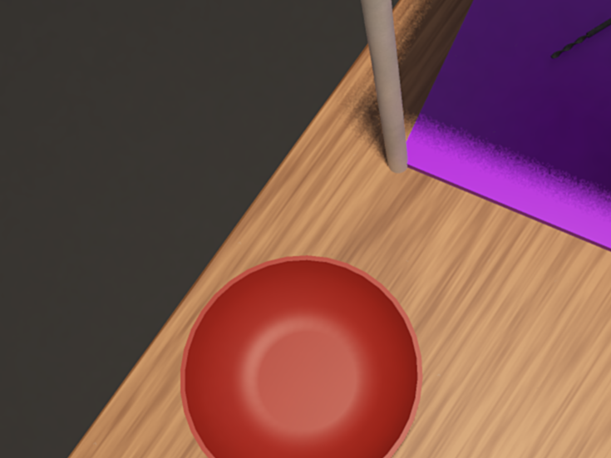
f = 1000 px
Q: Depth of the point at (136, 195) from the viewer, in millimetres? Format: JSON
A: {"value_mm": 1597}
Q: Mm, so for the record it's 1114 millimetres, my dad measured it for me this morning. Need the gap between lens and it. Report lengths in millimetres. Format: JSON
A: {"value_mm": 1114}
